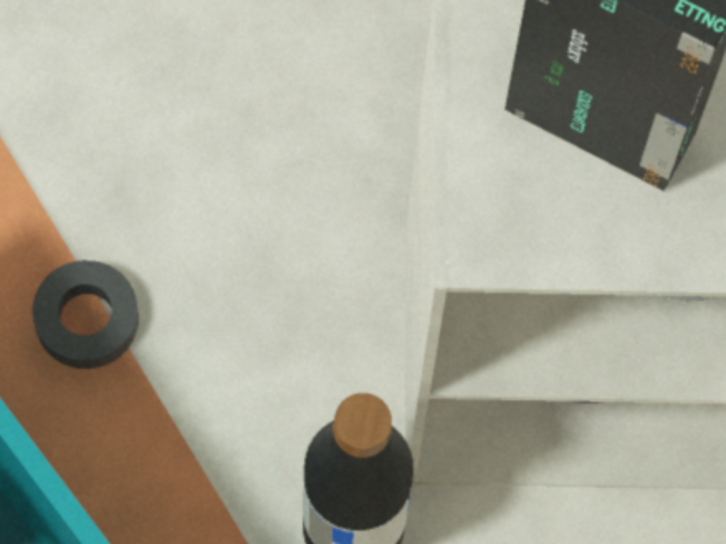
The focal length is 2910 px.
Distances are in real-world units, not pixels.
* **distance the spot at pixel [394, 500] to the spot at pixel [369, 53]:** 0.35 metres.
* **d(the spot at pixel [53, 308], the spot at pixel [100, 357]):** 0.04 metres.
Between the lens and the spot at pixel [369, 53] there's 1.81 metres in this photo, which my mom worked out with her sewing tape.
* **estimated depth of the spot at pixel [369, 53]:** 1.81 metres.
